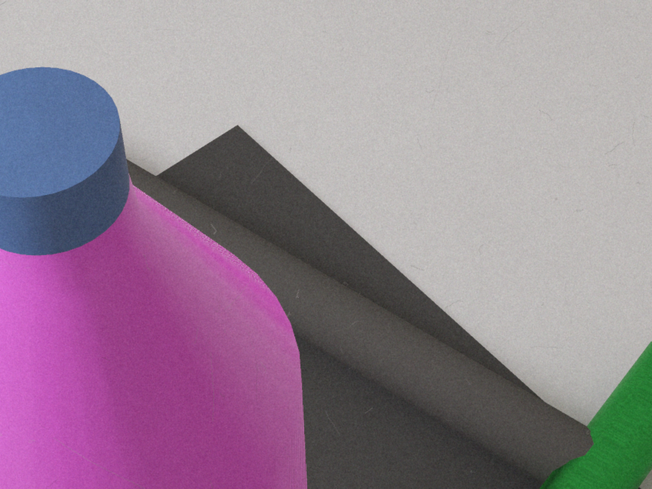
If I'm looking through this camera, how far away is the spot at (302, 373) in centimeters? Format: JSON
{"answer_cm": 64.3}
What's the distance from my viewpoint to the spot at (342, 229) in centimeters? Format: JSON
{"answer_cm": 68.4}
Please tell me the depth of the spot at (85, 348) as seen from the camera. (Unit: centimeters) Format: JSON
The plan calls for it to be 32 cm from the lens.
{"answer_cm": 31.7}
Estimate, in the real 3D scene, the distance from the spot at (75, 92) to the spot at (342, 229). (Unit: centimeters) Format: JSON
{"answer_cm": 38.1}
